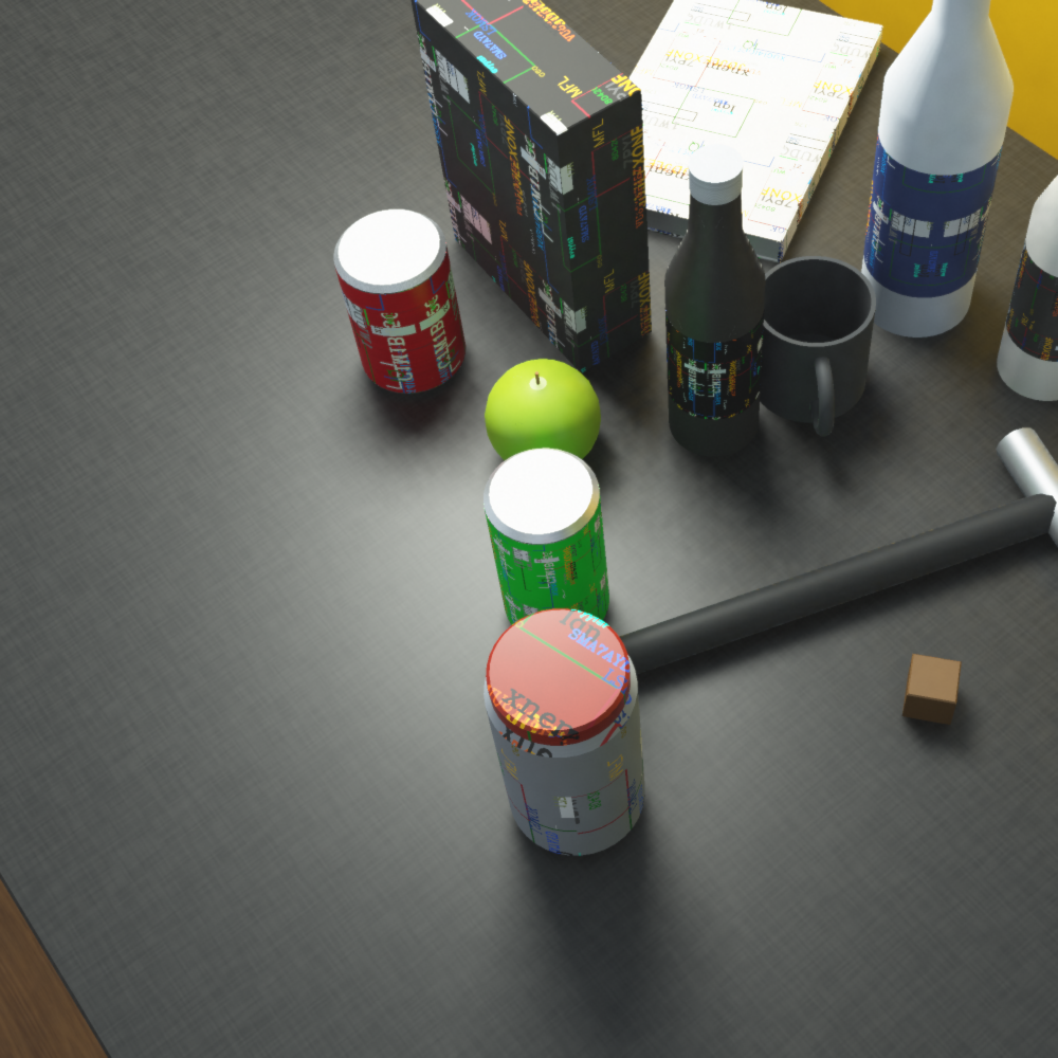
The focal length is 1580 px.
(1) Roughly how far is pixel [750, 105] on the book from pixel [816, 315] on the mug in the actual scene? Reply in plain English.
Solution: It comes to 8.5 inches.
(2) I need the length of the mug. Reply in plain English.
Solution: Somewhere around 4.4 inches.
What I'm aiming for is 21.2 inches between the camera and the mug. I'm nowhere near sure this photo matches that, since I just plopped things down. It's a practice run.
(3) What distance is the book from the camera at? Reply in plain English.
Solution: Somewhere near 47 inches.
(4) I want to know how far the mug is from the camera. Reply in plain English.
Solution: 42.3 inches.
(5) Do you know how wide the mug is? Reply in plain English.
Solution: Just about 2.7 inches.
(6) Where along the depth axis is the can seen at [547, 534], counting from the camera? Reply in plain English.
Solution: Maybe 34.5 inches.
